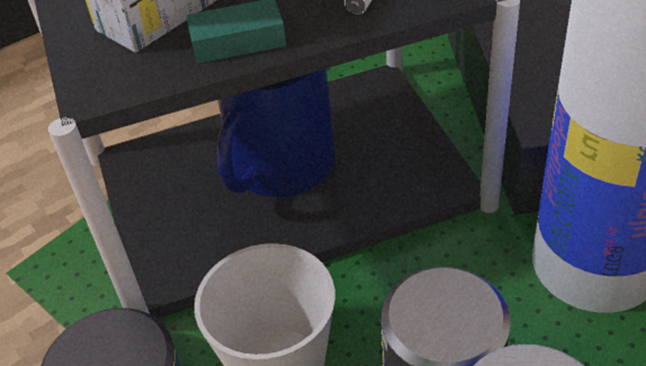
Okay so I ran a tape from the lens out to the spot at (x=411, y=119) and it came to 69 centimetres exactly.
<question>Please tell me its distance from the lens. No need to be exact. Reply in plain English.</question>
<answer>Along the camera's viewing axis, the spot at (x=411, y=119) is 69 centimetres out.</answer>
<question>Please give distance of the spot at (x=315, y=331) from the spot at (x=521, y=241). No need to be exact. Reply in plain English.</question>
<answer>The Euclidean distance from the spot at (x=315, y=331) to the spot at (x=521, y=241) measures 20 centimetres.</answer>
